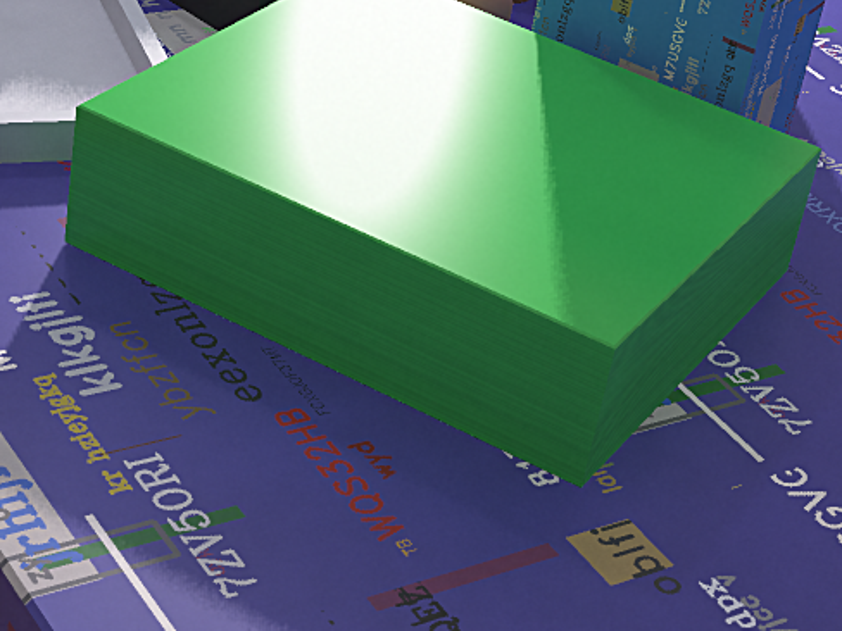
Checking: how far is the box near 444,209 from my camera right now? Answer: It's about 72.3 centimeters away.
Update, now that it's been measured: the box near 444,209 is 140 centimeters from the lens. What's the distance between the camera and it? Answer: 140 centimeters.
